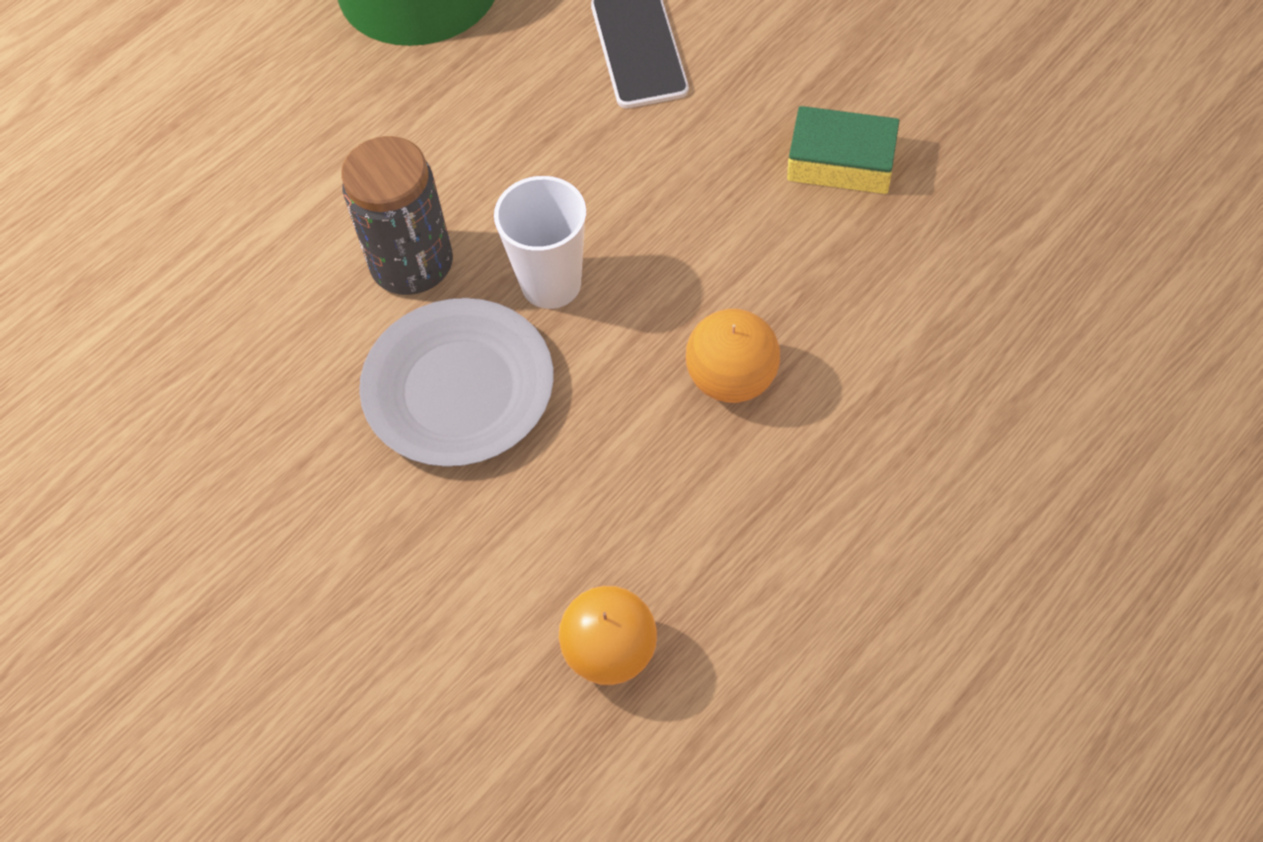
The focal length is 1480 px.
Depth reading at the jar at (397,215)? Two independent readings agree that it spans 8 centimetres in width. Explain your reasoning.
Actual span = 8.0 cm, as given
Edge pixels: (355, 229), (440, 201)
Span in the image = √((440 - 355)² + (229 - 201)²) = 89 px
Depth = focal length × actual span / span in the image = 1480 × 8.0 / 89 = 133.0 cm
